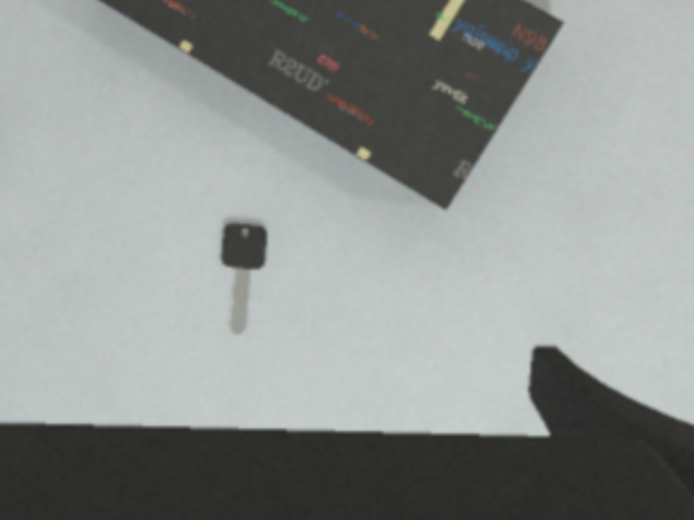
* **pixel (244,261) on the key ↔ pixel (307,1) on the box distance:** 12 cm.
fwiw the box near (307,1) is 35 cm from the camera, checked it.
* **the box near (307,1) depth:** 35 cm.
